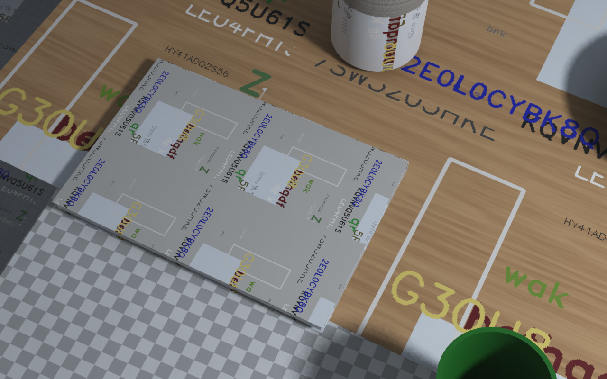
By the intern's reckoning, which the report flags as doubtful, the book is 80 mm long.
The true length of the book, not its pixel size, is 217 mm.
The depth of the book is 654 mm.
